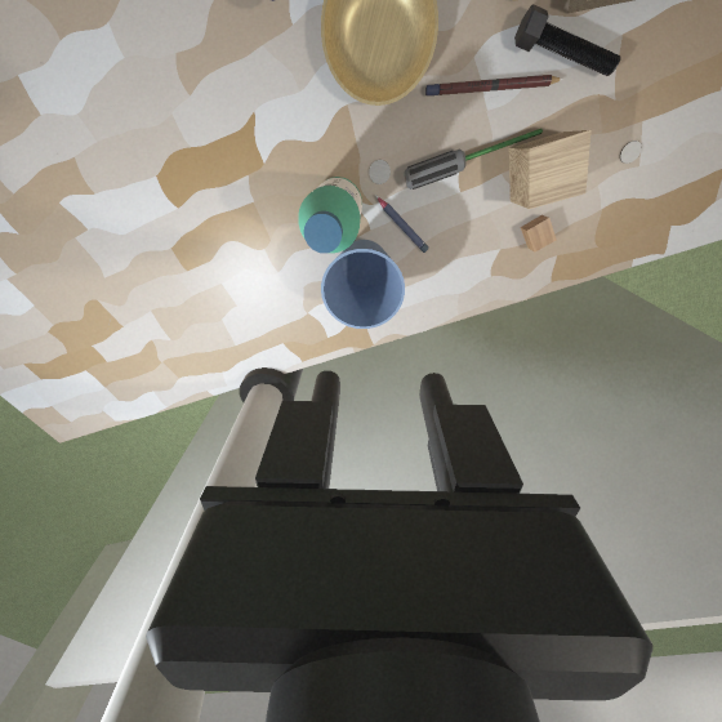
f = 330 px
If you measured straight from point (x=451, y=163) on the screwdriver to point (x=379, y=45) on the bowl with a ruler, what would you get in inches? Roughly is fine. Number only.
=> 5
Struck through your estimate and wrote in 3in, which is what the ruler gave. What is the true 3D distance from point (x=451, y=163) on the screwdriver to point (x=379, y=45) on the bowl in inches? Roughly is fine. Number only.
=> 3
